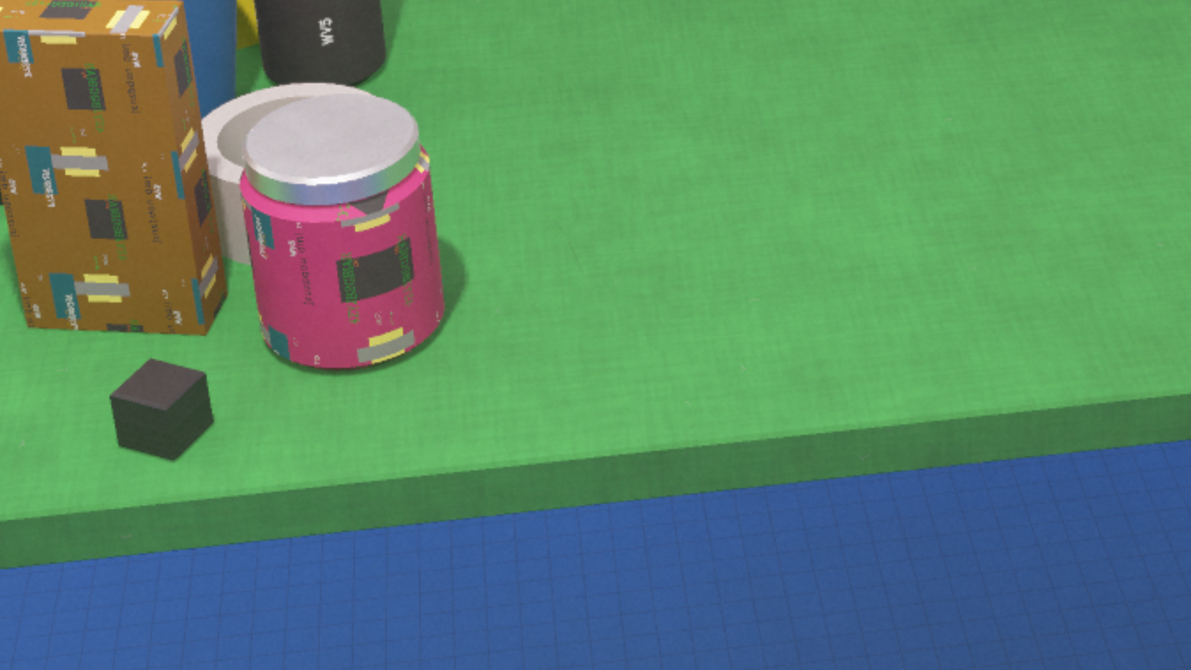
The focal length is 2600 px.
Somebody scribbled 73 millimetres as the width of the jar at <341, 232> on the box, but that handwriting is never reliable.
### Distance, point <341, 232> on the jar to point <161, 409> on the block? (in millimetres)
110 millimetres

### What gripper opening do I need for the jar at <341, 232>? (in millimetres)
85 millimetres

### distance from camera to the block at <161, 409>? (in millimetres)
1153 millimetres

